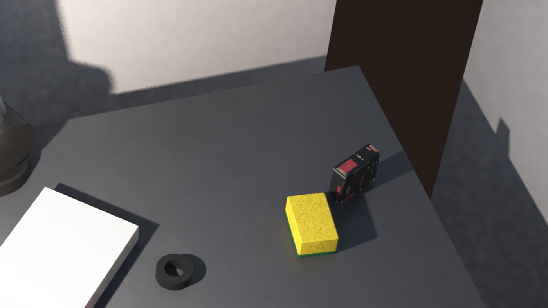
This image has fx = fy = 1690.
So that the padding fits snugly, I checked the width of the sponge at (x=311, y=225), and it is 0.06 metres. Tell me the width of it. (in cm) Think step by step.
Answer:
Real size = 6.0 cm (given)
There's nothing to calculate: the width is 6.0 cm.
